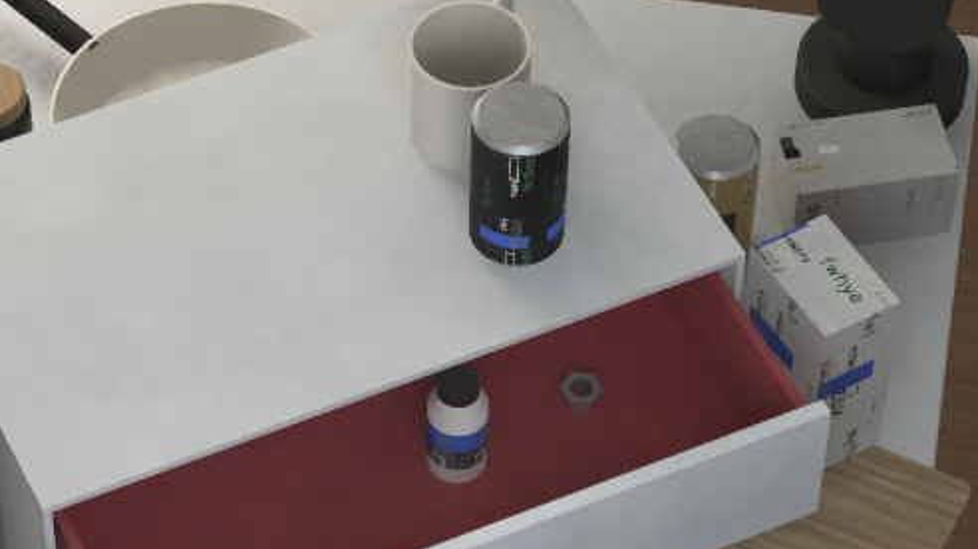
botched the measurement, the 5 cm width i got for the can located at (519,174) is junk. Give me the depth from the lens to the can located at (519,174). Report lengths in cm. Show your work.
Real size ~ 6.4 cm
Opposite edges: (472, 172), (567, 175)
Size in the image = sqrt((567 - 472)**2 + (175 - 172)**2) = 95 px
Focal length ~ 4040 px
Distance from the camera = focal length * real size / size in the image = 4040 * 6.4 / 95 = 272.2 cm
